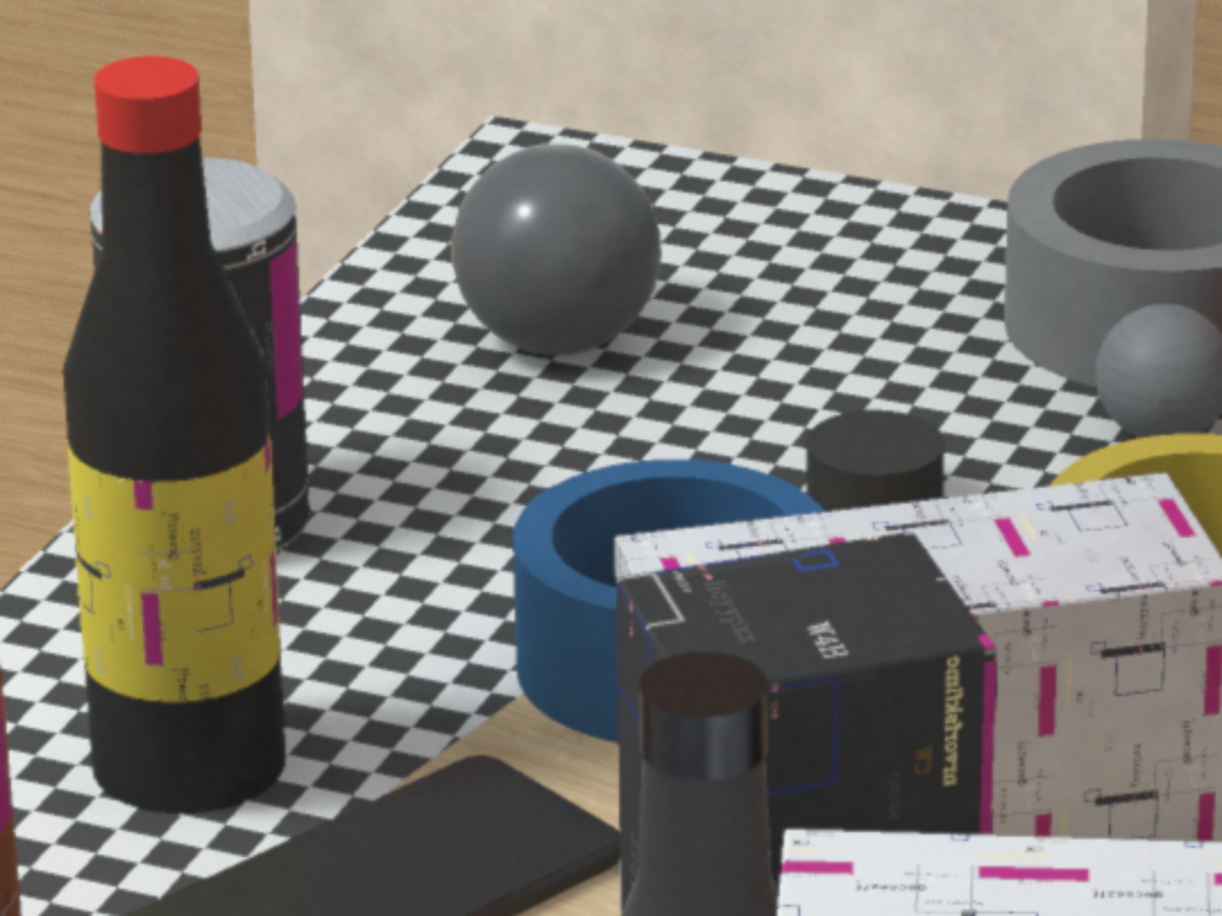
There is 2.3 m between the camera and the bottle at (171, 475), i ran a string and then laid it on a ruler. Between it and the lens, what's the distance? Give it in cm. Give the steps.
Depth = 230.0 cm (from the question)
Answer: 230.0 cm
